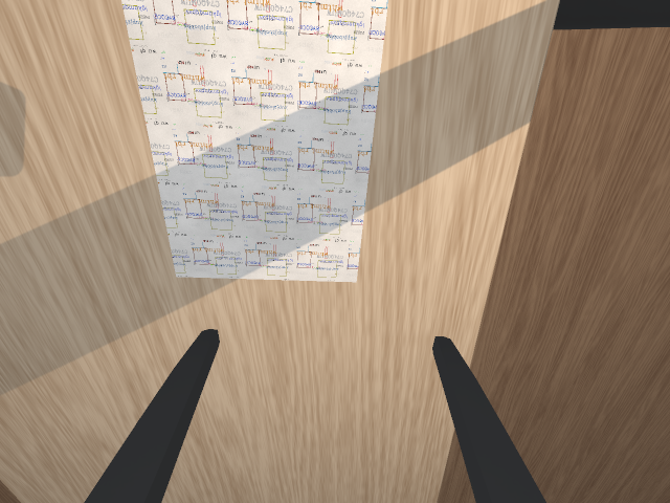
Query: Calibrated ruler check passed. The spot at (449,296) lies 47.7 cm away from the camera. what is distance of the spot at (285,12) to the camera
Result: 31 cm
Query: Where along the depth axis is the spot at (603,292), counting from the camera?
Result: 157 cm
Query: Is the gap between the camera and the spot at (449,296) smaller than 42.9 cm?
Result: no
